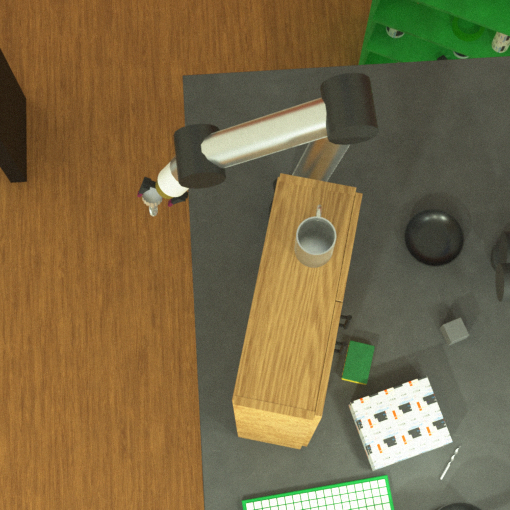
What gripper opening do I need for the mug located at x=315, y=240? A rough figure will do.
8cm.
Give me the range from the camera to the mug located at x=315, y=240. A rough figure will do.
212cm.
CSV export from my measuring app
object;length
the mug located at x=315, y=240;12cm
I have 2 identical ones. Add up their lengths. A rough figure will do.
24cm.
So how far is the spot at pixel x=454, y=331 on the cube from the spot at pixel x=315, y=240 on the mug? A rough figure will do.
69cm.
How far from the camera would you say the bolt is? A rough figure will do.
250cm.
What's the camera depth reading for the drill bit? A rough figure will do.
262cm.
